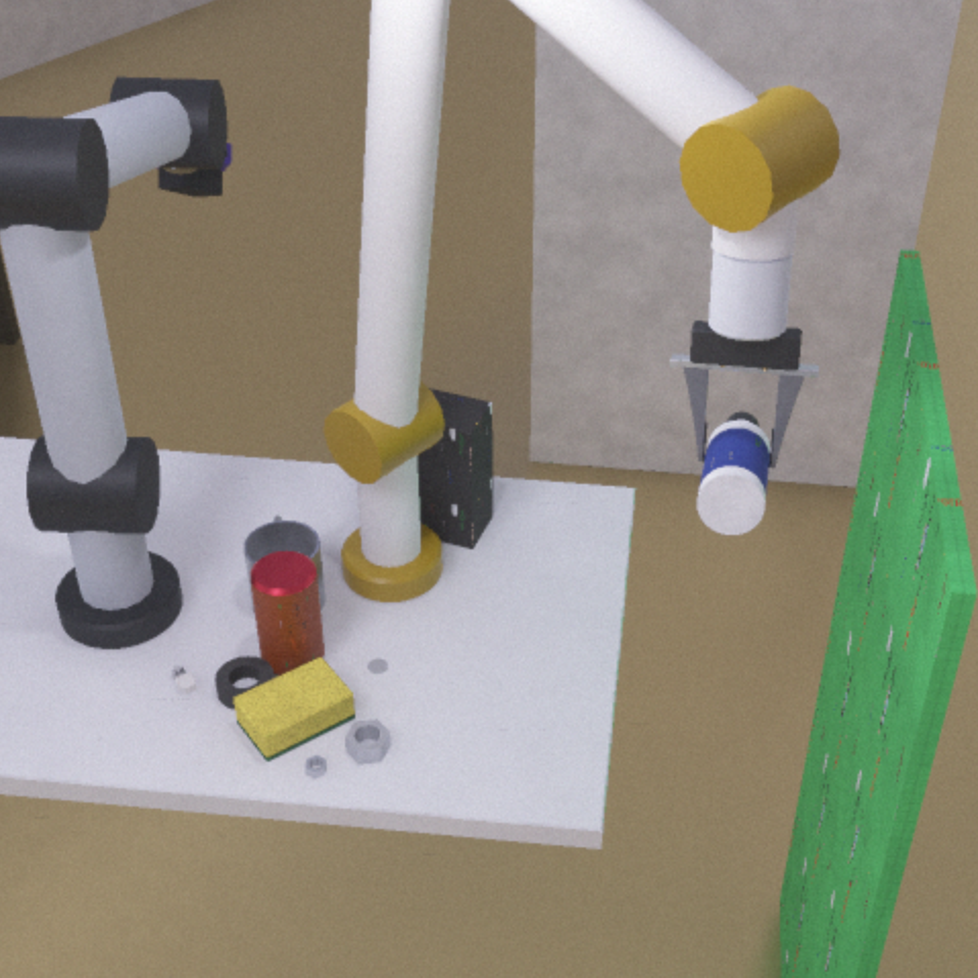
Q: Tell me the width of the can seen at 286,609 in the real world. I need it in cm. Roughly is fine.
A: It's about 6 centimetres across.
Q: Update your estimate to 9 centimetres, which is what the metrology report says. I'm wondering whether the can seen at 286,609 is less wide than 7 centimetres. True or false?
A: false
